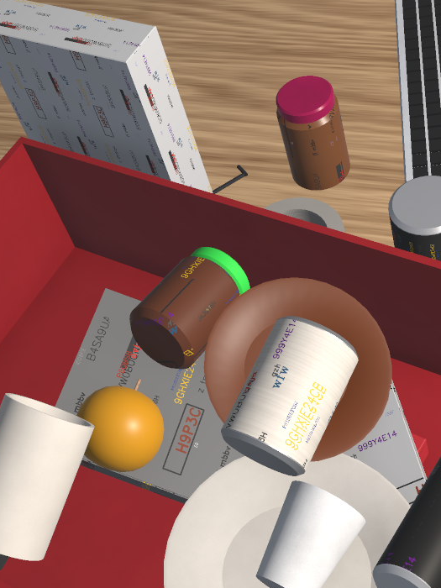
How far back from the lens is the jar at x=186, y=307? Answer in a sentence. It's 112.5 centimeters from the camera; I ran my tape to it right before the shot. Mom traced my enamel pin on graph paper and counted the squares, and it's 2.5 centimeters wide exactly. The depth of the jar at x=186, y=307 is 112.5 centimeters.
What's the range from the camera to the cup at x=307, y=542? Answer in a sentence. The distance between the lens and the cup at x=307, y=542 is 99.3 centimeters.
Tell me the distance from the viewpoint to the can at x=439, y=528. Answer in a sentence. The depth at the can at x=439, y=528 is 96.6 centimeters.
